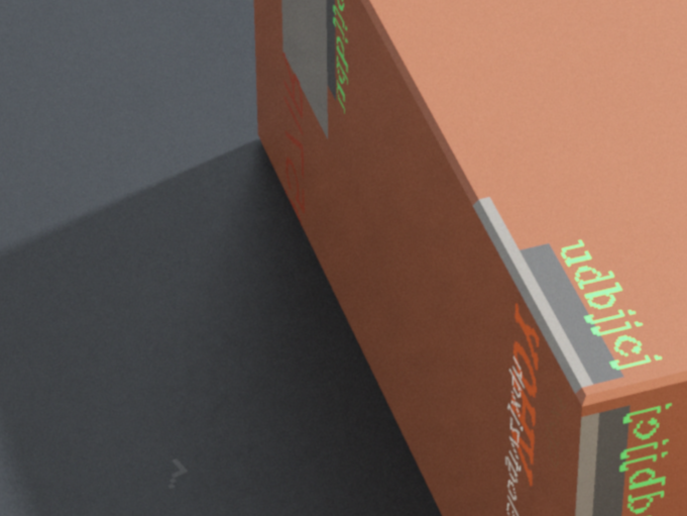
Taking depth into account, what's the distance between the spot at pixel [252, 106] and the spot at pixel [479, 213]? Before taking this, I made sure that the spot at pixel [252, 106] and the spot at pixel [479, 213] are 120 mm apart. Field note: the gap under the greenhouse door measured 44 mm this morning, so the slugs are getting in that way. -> 120 mm
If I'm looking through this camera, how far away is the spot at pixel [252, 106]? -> roughly 503 mm
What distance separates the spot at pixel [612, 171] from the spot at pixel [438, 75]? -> roughly 28 mm
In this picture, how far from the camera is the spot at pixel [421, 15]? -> roughly 415 mm
